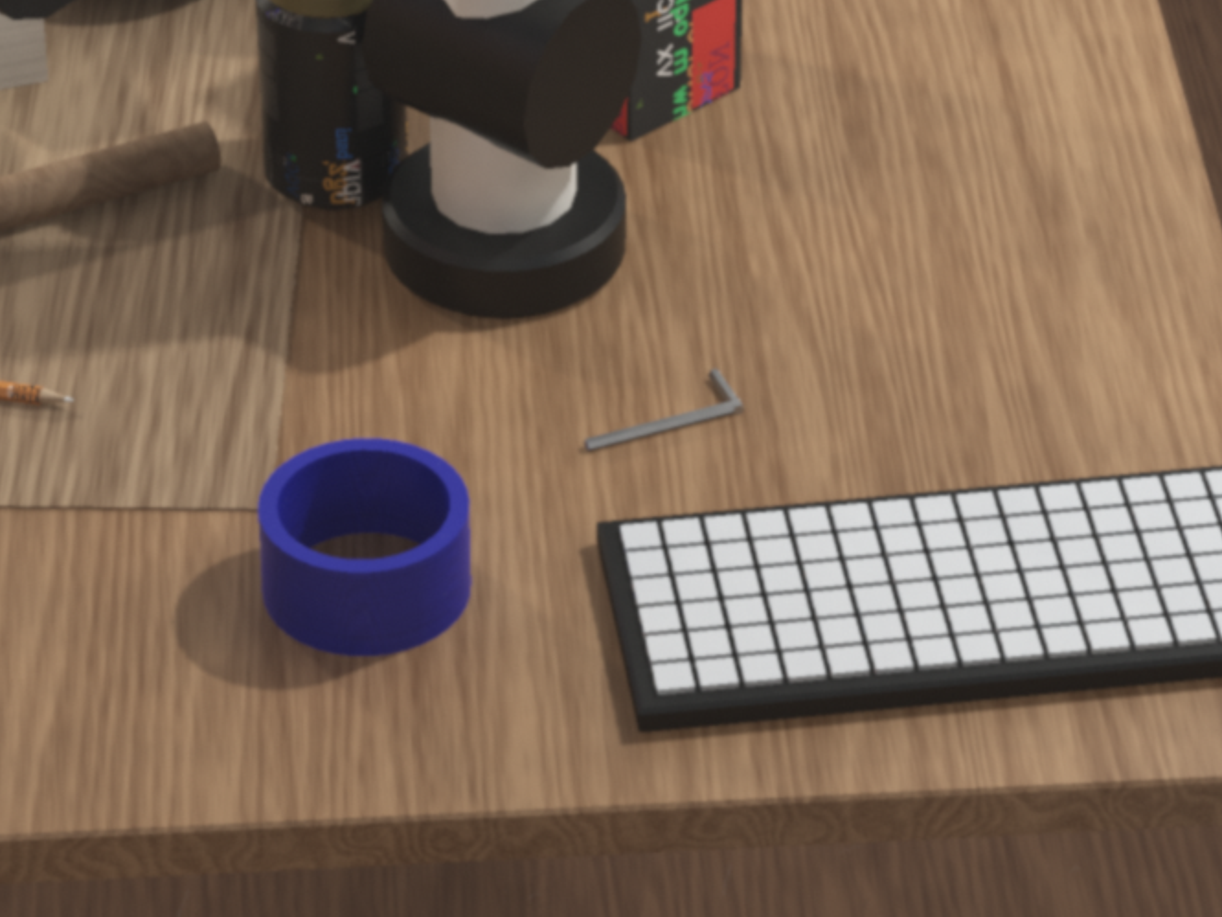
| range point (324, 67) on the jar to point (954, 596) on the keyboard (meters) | 0.42 |
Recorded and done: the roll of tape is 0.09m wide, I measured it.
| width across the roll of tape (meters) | 0.09 |
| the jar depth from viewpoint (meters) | 2.44 |
